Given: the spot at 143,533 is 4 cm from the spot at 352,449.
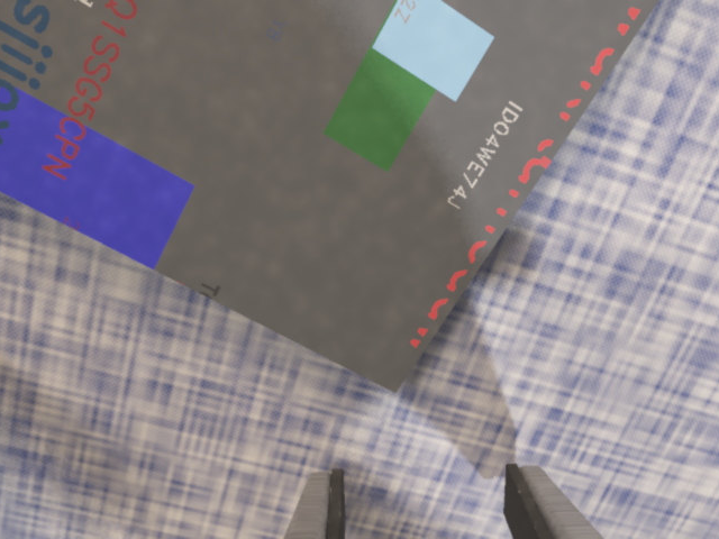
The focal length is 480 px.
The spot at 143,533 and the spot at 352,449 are 4 cm apart.
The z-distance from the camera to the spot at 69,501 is 8 cm.
